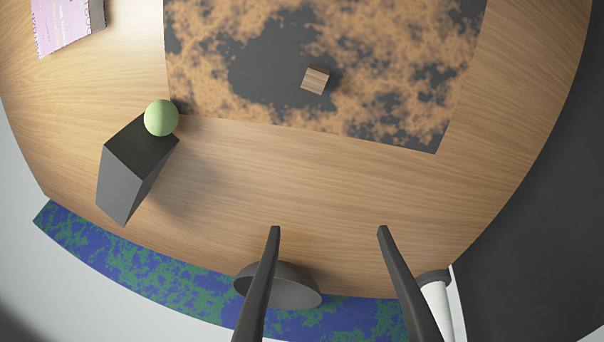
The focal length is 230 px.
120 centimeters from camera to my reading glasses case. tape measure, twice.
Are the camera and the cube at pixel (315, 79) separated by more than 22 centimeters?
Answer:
nope
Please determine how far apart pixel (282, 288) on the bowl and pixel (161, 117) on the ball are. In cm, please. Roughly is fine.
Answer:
42 centimeters
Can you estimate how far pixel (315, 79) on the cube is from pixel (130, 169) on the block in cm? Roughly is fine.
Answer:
21 centimeters
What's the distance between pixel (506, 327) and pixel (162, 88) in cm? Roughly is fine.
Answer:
77 centimeters
